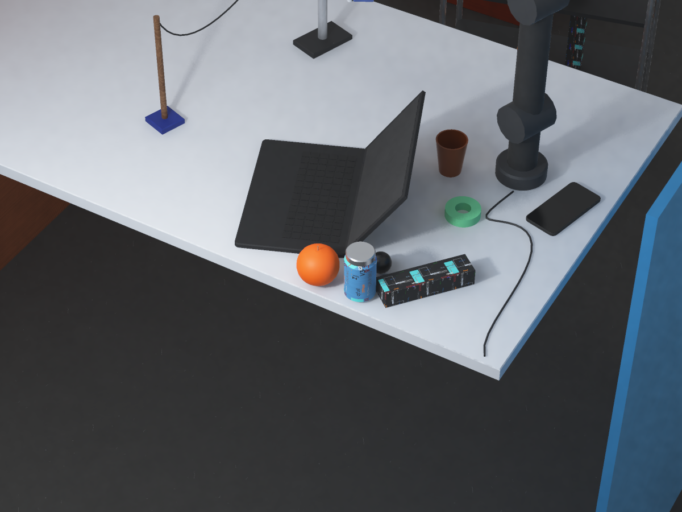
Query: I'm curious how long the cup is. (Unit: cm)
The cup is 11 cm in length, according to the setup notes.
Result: 11 cm.
